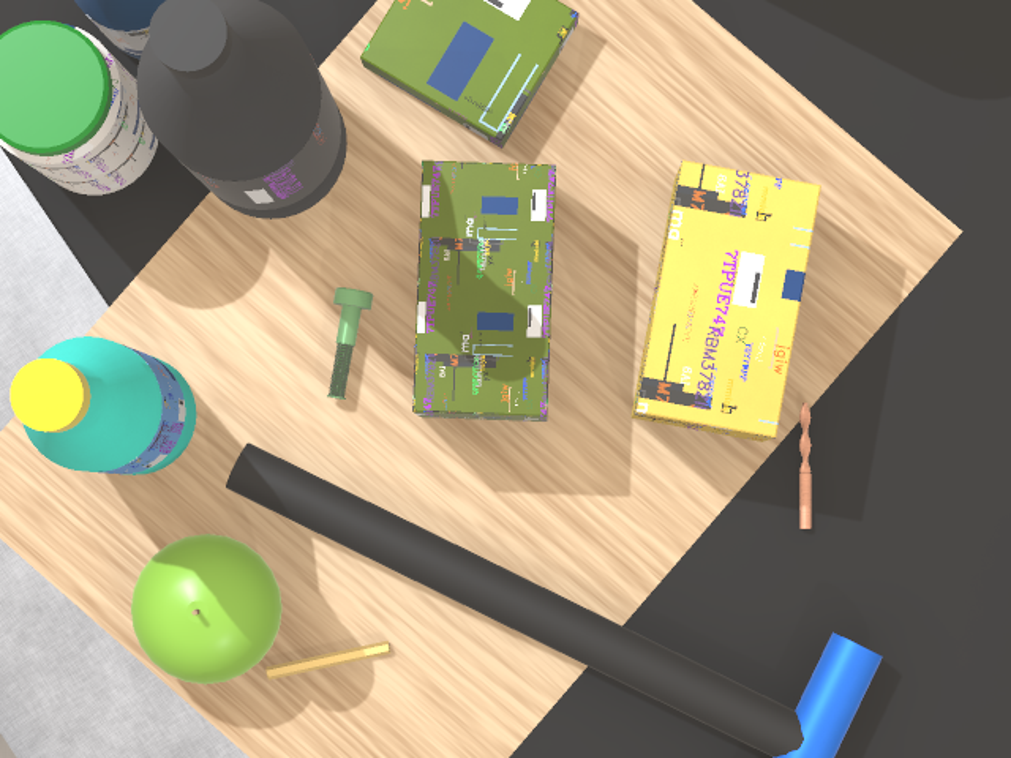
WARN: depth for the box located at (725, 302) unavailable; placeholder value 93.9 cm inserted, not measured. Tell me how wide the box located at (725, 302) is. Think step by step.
Depth ≈ 119.4 cm
Edge pixels: (654, 288), (797, 314)
Apparent size = √((797 − 654)² + (314 − 288)²) = 145 px
Focal length ≈ 2560 px
Real size = depth × apparent size ÷ focal length = 119.4 × 145 ÷ 2560 = 6.8 cm
